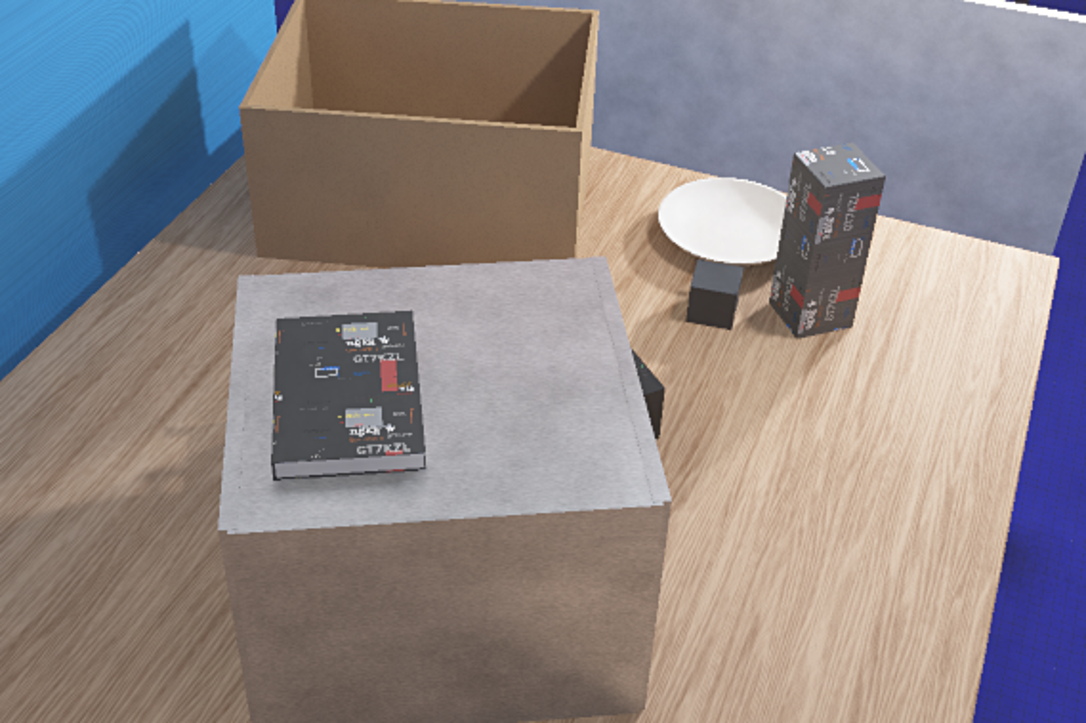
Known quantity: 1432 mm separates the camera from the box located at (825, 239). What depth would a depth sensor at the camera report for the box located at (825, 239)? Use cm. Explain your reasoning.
Depth = 143.2 cm (from the question)
So the depth is 143.2 cm.
